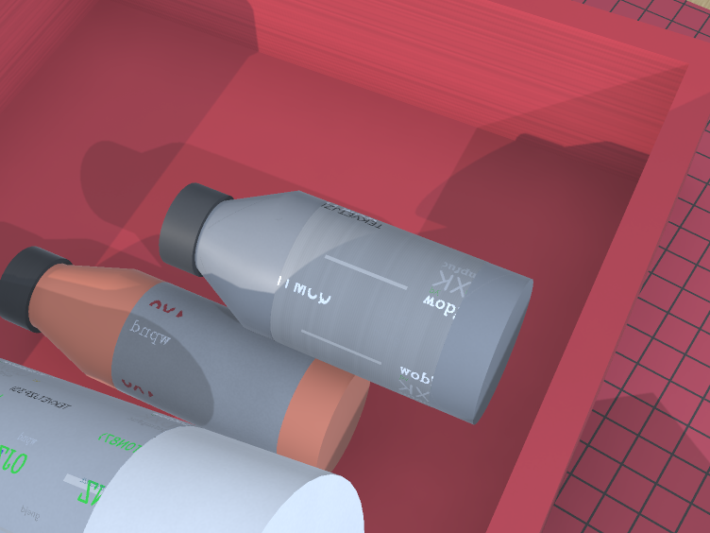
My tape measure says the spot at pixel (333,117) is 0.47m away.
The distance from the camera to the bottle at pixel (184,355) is 0.358m.
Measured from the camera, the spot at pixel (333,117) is 0.47m away.
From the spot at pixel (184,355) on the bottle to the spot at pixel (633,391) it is 0.166m.
